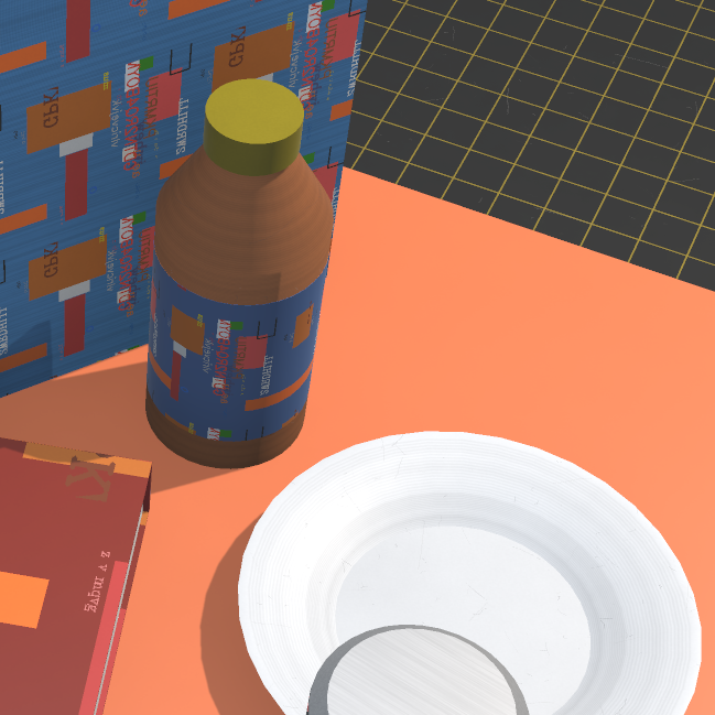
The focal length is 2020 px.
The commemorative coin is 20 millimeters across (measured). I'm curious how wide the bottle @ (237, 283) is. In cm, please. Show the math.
Depth ≈ 64.8 cm
Endpoints: (152, 268), (324, 279)
Size in pixels = sqrt((324 - 152)^2 + (279 - 268)^2) = 172 px
Real size = depth * size in pixels / focal length = 64.8 * 172 / 2020 = 5.5 cm
